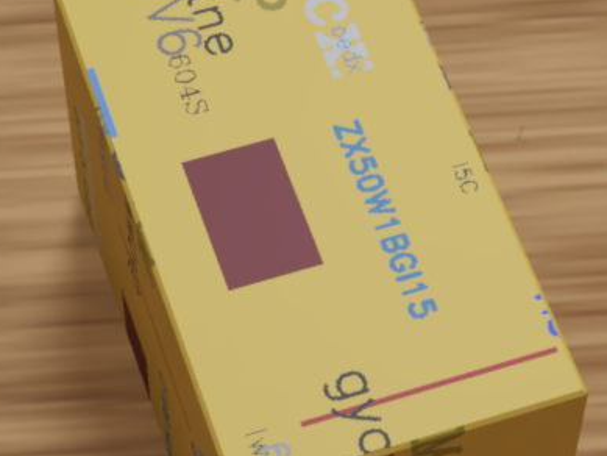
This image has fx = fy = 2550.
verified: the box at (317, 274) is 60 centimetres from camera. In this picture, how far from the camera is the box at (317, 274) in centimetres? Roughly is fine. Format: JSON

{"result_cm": 60}

